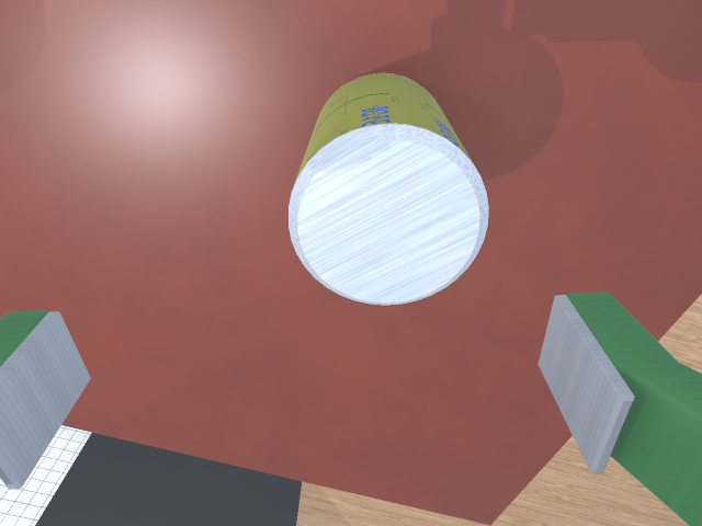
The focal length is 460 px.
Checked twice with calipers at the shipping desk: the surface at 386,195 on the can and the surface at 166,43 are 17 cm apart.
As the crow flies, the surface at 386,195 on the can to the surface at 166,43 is 17 cm.
